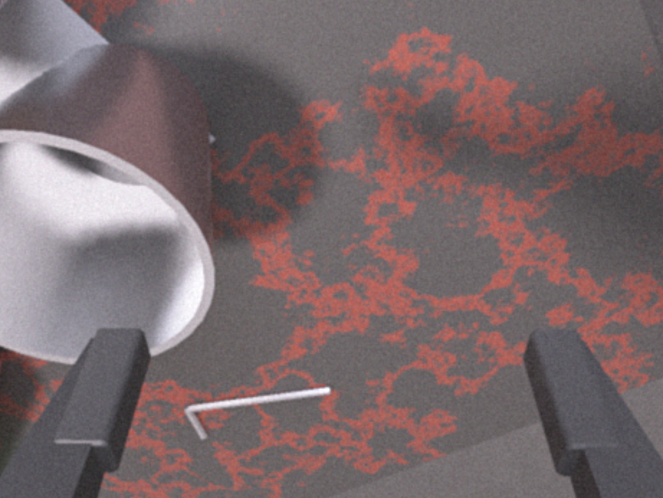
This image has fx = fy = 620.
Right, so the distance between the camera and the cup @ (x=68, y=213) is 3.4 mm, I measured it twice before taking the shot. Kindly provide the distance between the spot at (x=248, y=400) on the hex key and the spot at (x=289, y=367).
The distance is about 34 mm.

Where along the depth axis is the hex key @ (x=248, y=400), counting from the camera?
Depth: 335 mm.

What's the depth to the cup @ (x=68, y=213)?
It looks closer to 221 mm, so I'd double-check that 3.4 mm.

